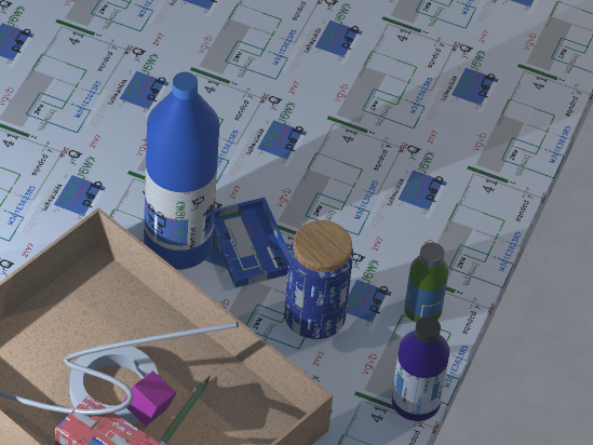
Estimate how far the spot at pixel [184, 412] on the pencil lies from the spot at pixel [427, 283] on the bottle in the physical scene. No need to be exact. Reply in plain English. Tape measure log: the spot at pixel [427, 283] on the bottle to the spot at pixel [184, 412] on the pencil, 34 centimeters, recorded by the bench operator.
34 centimeters
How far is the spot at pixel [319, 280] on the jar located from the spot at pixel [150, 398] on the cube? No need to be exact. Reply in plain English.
It comes to 25 centimeters.
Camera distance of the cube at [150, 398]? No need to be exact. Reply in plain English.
That's 329 centimeters.
